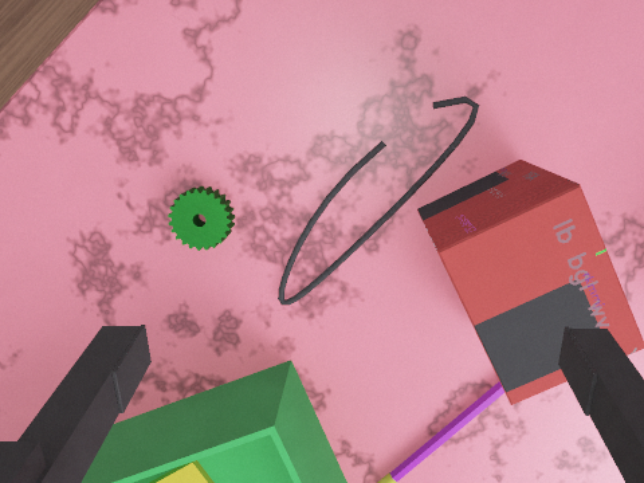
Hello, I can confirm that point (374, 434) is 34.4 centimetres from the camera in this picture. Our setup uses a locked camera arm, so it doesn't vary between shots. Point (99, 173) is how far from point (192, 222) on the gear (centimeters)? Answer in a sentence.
As the crow flies, point (192, 222) on the gear to point (99, 173) is 5.7 centimetres.
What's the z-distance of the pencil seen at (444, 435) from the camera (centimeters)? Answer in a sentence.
Relative to the camera, the pencil seen at (444, 435) sits at a depth of 33.4 centimetres.
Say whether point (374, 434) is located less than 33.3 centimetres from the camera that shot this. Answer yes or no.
No
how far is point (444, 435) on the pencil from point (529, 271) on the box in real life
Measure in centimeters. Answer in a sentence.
Measured point to point, point (529, 271) on the box and point (444, 435) on the pencil are 14.8 centimetres apart.
